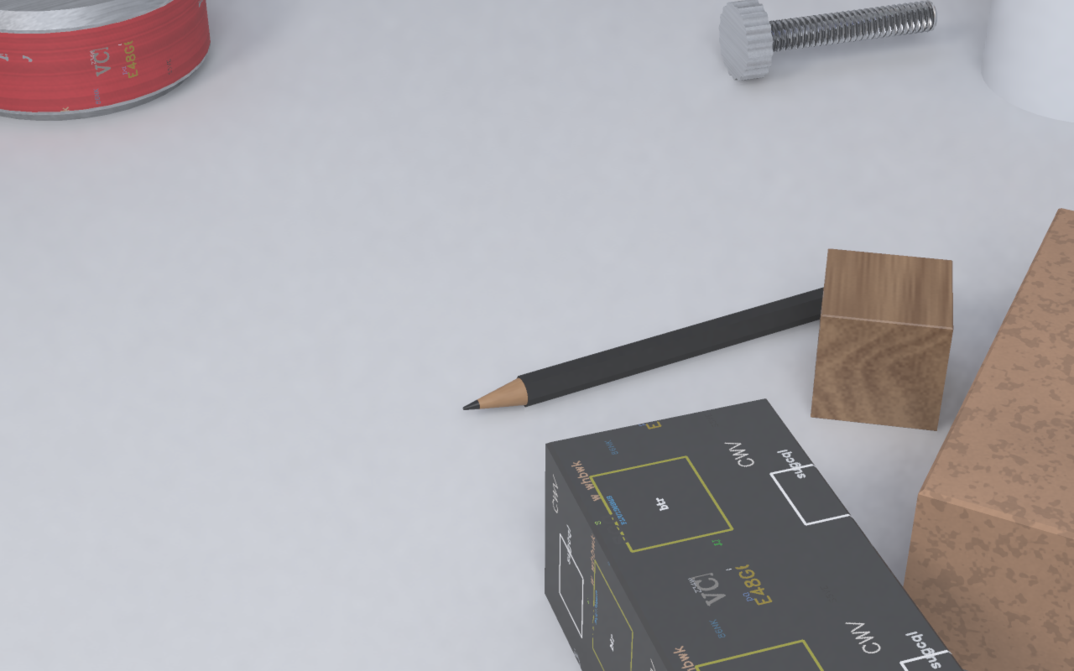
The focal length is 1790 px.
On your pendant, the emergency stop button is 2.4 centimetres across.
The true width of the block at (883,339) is 2.9 centimetres.
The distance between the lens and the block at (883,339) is 39.5 centimetres.
